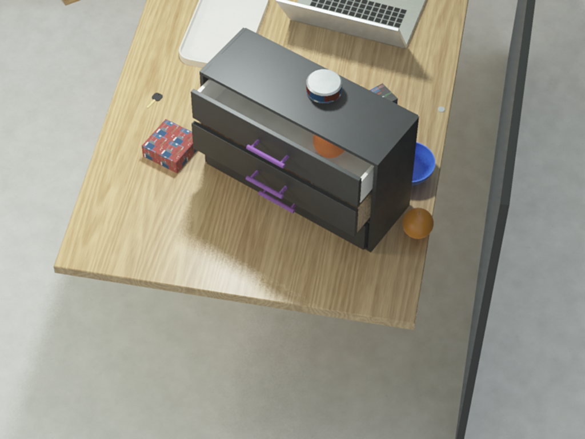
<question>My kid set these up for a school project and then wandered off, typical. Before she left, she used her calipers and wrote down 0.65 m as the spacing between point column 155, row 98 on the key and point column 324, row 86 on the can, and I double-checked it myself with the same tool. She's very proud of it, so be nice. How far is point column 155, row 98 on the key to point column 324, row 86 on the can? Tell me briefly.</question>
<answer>No need to estimate: it's 0.65 m.</answer>
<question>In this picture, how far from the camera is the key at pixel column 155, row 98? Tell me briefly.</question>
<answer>Depth: 4.07 m.</answer>
